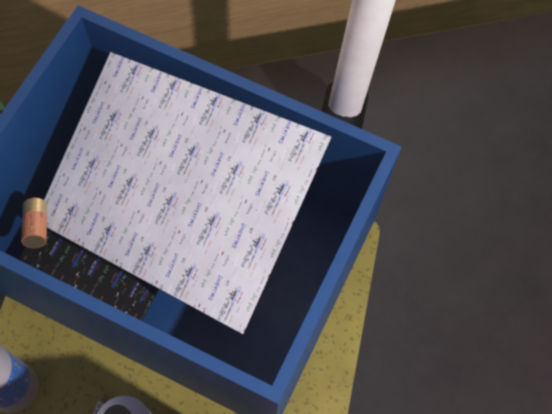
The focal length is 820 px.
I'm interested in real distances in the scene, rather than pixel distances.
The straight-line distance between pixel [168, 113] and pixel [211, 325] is 28.4cm.
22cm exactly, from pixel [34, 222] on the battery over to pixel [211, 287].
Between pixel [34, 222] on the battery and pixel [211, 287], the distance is 22cm.
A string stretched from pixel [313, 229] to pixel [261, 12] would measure 49.9cm.
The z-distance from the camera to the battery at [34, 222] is 88.8cm.
